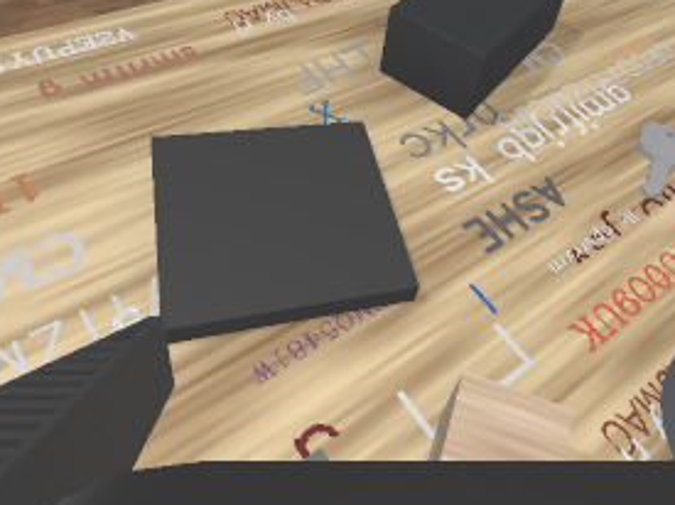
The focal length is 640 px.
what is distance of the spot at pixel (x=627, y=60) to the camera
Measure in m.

It's roughly 0.282 m from the lens.

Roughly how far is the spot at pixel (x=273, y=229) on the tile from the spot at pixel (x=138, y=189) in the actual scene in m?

0.048 m or so.

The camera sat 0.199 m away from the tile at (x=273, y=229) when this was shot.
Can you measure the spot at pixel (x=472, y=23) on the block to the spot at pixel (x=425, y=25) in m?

Straight line: 0.019 m.

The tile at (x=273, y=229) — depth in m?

The stated value is 0.199 m.

